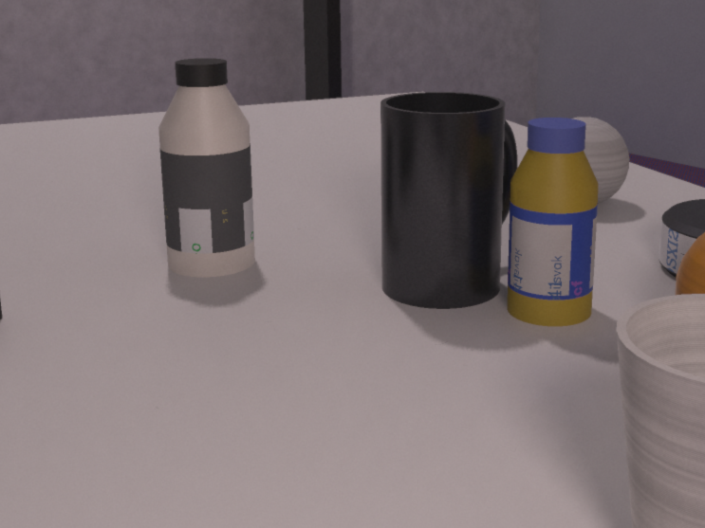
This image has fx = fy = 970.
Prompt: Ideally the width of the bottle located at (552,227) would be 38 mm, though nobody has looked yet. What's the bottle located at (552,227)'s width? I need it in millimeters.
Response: about 45 mm

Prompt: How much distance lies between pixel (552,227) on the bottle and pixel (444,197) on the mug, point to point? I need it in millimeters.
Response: about 60 mm

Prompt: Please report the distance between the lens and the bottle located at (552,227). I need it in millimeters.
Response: about 496 mm

